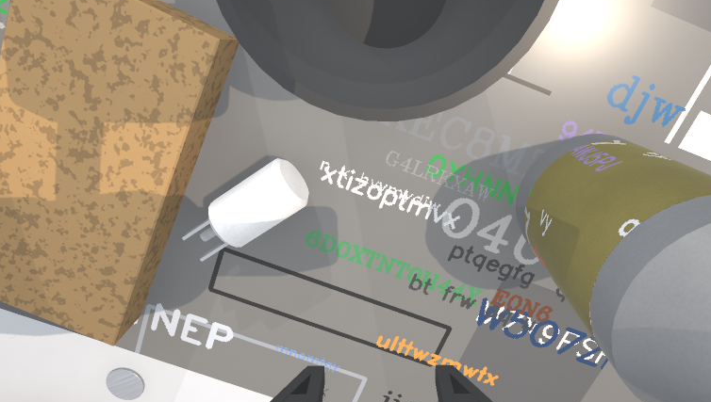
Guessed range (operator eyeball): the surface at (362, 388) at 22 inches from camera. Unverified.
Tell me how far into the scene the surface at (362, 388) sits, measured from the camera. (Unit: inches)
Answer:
The depth is 10.3 inches.
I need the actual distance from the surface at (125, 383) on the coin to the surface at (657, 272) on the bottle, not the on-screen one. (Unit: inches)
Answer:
Around 10.7 inches, point to point.
